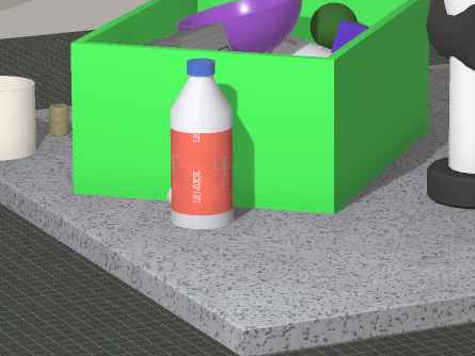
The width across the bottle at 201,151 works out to 0.2 ft.
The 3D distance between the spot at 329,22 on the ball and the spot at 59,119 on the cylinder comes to 1.1 ft.
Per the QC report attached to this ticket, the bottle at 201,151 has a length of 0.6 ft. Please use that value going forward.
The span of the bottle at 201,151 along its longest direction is 0.6 ft.
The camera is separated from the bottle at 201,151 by 10.3 ft.
